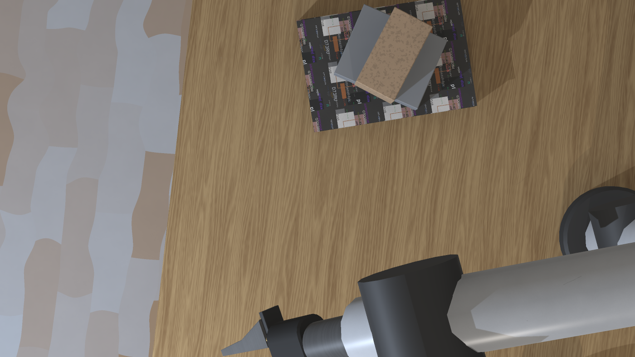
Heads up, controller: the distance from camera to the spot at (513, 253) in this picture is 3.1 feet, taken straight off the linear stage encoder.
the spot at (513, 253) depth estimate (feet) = 3.1
